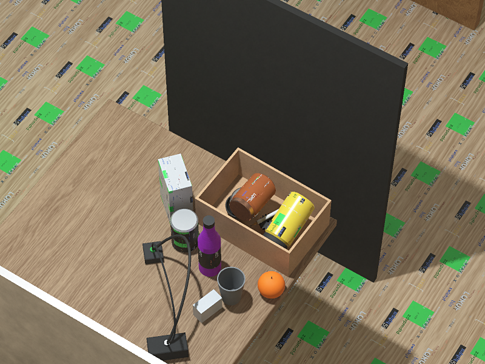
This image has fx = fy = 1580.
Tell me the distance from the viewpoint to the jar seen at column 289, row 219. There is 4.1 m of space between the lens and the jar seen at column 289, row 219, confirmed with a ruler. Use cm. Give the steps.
Depth = 410.0 cm (from the question)
No estimate is needed, so the answer is 410.0 cm.
